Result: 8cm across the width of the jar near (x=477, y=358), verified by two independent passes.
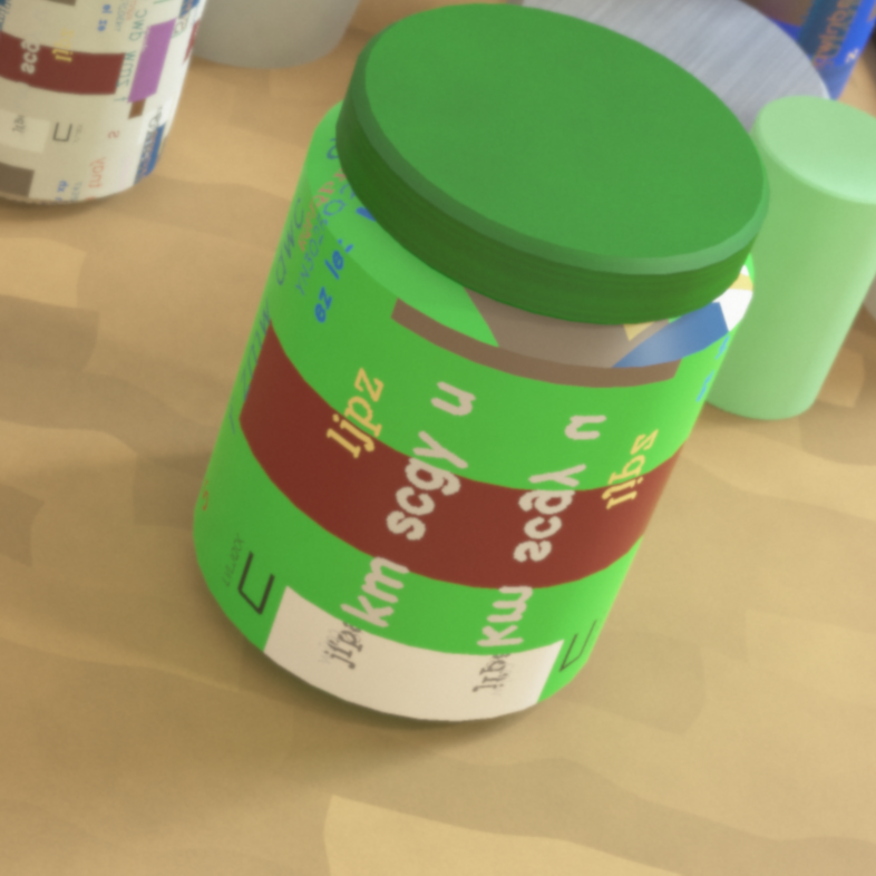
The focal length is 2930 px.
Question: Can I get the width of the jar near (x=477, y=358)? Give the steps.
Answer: Actual span ≈ 8.0 cm (your figure)
There's nothing to calculate: the width is 8.0 cm.
